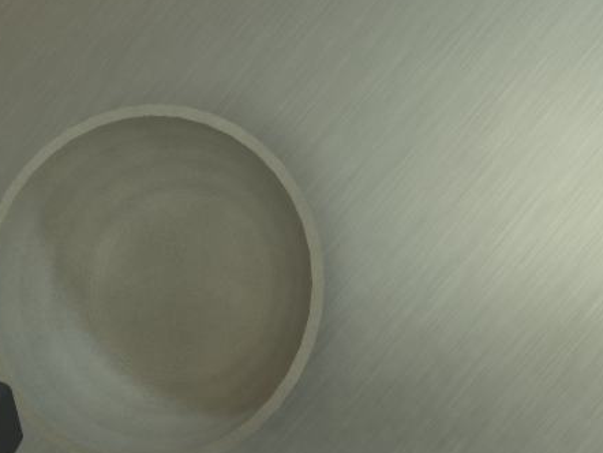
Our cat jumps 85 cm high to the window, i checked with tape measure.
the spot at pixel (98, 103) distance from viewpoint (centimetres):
21.6
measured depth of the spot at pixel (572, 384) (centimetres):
18.1
